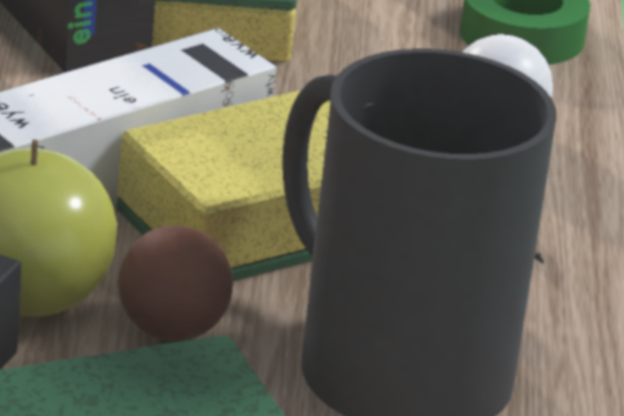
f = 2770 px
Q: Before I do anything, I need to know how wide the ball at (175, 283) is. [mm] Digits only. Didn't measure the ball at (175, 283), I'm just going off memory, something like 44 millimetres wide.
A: 42
